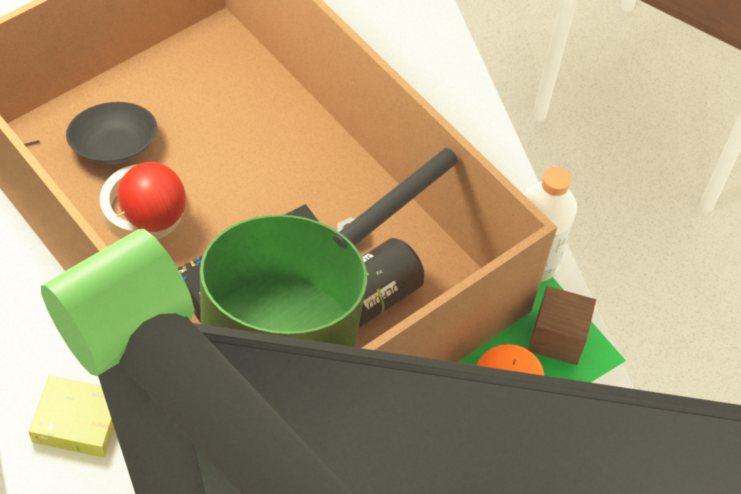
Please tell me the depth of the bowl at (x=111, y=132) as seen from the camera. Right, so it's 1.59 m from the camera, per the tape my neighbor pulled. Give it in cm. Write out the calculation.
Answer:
Depth = 159.0 cm (your figure)
No estimate is needed, so the answer is 159.0 cm.
